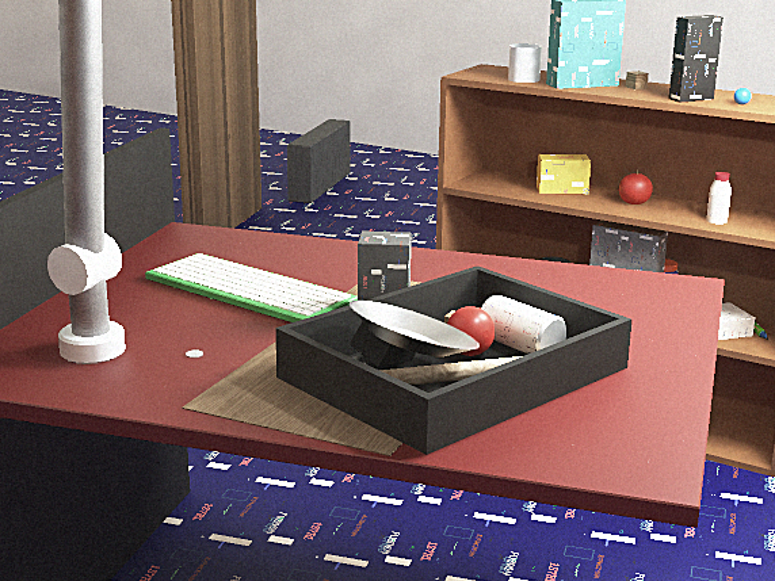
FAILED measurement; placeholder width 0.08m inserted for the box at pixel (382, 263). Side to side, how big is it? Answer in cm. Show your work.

Depth: about 182.0 cm
Endpoints: (358, 266), (409, 266)
Apparent size = 409 - 358 = 51 px
Focal length: about 1190 px
Actual size = depth * apparent size / focal length = 182.0 * 51 / 1190 = 7.8 cm
